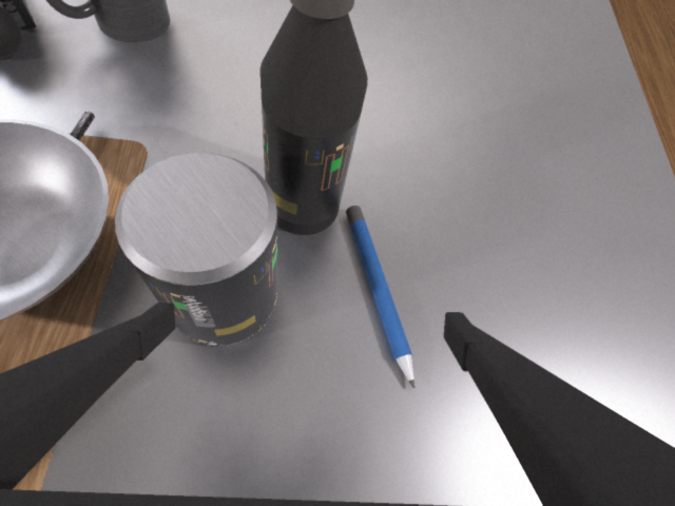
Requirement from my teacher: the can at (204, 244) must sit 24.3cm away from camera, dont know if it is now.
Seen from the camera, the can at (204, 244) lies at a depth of 18.8cm.
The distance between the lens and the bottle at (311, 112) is 21.3cm.
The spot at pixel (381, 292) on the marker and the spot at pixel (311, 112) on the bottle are 13.7cm apart.
